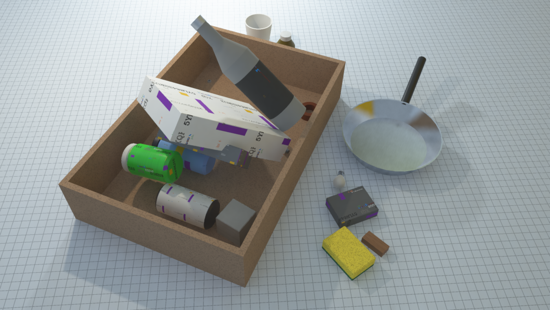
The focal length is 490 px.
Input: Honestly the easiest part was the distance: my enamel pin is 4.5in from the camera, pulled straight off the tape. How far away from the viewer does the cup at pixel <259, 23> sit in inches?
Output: 56.4in
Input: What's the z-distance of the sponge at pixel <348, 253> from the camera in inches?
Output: 38.4in
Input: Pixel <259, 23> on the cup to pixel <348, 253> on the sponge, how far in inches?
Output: 30in
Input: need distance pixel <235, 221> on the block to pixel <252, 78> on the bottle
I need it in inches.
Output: 11.8in
